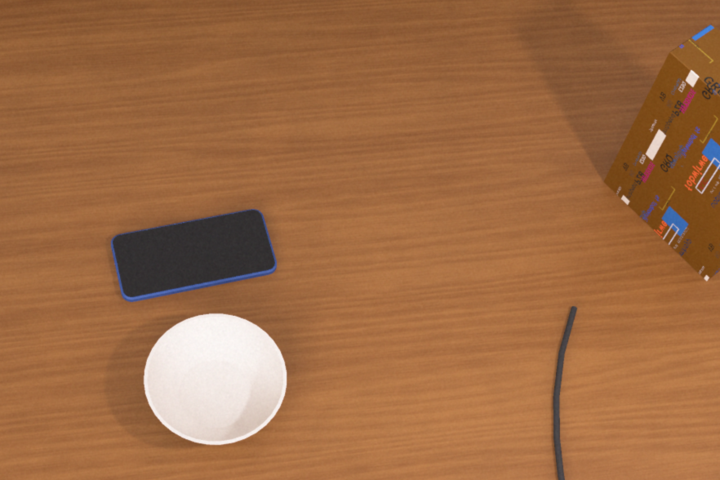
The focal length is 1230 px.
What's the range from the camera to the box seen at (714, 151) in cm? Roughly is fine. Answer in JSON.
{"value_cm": 118}
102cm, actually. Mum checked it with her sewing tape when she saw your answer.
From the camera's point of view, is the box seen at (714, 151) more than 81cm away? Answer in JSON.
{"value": true}
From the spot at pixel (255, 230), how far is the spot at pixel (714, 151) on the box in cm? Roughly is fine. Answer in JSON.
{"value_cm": 39}
